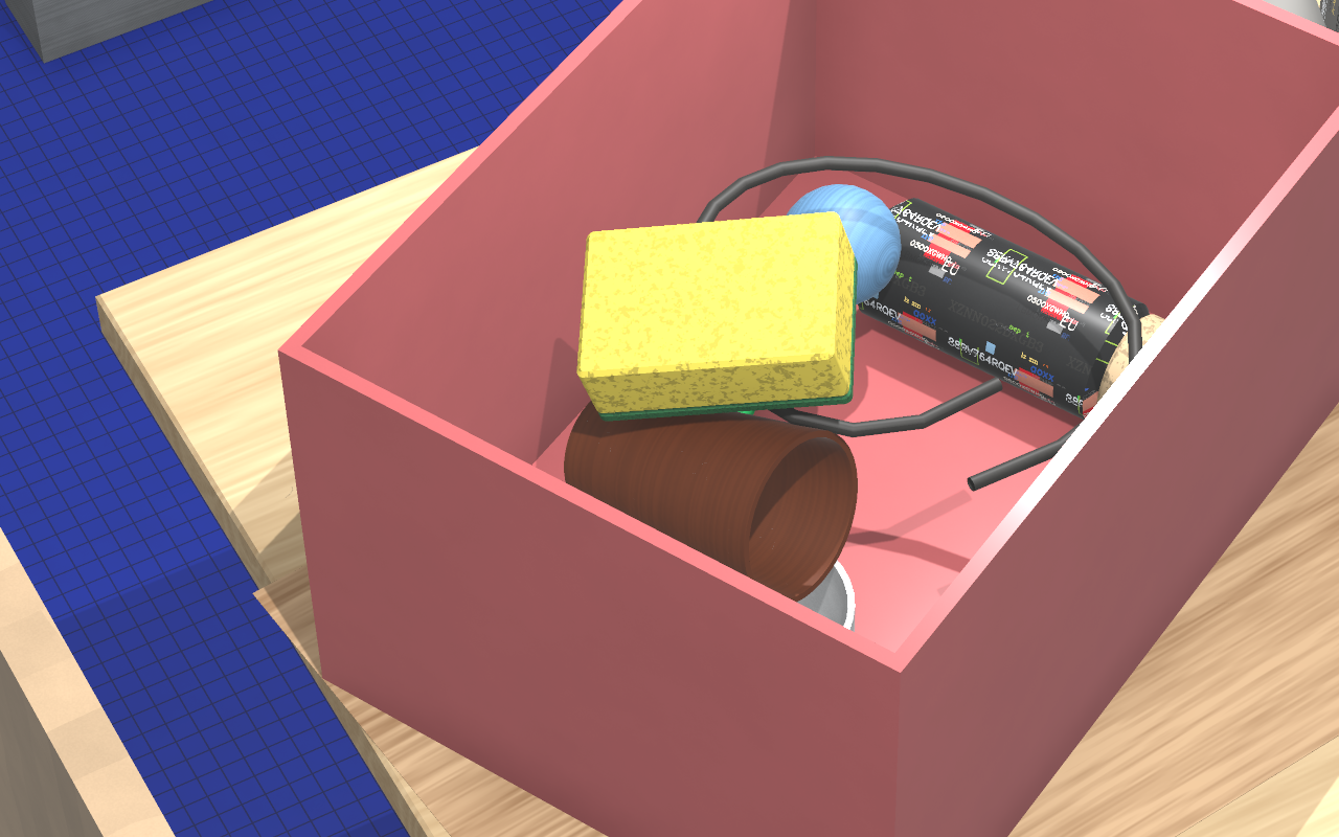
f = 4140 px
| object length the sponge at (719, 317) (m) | 0.12 |
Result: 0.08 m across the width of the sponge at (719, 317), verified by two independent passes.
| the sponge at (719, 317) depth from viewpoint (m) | 1.72 |
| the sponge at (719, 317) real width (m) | 0.08 |
